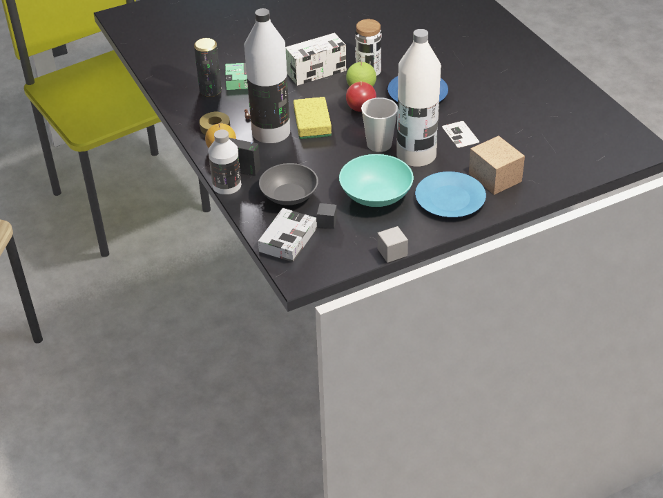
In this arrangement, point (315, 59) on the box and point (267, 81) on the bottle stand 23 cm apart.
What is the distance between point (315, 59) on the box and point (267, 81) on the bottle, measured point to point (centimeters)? From point (315, 59) on the box to point (267, 81) on the bottle it is 23 cm.
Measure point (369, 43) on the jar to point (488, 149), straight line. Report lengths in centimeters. Measured point to point, point (369, 43) on the jar and point (488, 149) are 36 cm apart.
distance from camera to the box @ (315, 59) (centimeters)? The camera sees the box @ (315, 59) at a depth of 215 cm.
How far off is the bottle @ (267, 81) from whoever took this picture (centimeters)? The range from the camera to the bottle @ (267, 81) is 195 cm.
